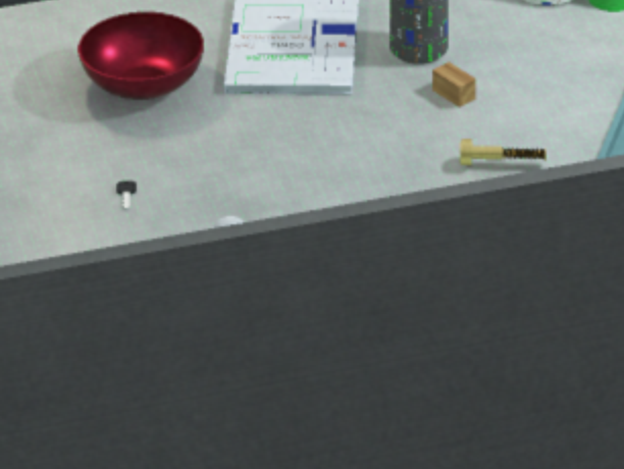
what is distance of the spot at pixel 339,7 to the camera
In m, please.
Close to 3.95 metres.
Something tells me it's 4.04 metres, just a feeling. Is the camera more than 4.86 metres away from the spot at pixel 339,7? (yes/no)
No
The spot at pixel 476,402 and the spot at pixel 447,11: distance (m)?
Roughly 0.74 metres in a straight line.
